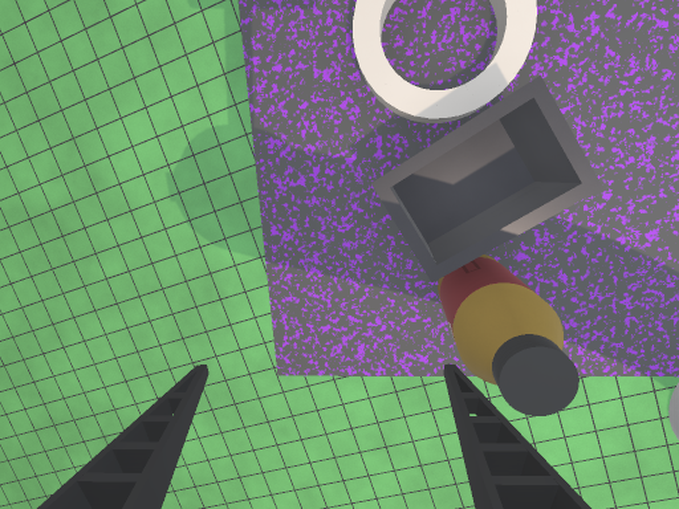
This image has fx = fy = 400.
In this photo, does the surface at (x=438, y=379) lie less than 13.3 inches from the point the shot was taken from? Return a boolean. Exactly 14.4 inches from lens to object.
False
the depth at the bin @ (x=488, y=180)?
12.6 inches
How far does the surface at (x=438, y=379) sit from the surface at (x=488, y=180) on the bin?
7.1 inches
